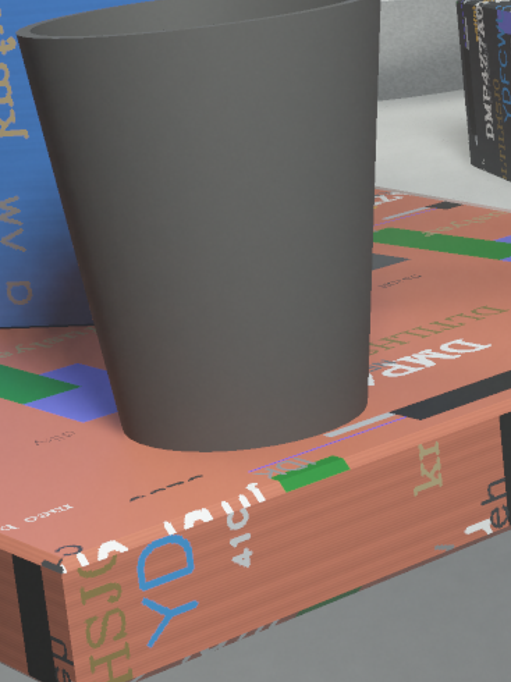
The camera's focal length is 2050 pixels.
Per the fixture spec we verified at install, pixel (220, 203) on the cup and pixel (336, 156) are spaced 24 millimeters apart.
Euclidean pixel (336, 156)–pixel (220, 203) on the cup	24 millimeters
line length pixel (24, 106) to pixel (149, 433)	121 millimeters
